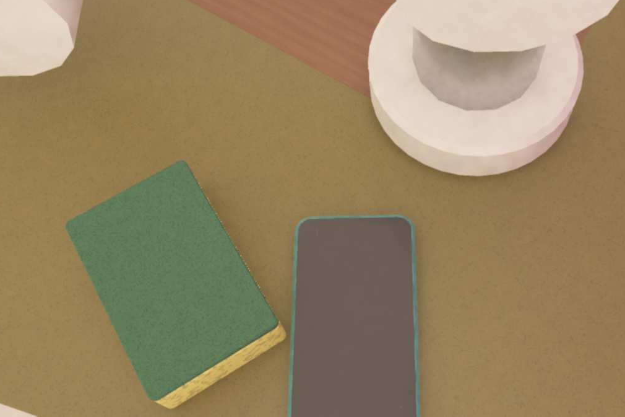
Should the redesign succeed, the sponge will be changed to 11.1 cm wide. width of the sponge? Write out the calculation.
Depth ≈ 40.3 cm
Edges: (111, 320), (236, 247)
Size in the image = √((236 − 111)² + (320 − 247)²) = 145 px
Focal length ≈ 760 px
Physical size = depth × size in the image ÷ focal length = 40.3 × 145 ÷ 760 = 7.7 cm
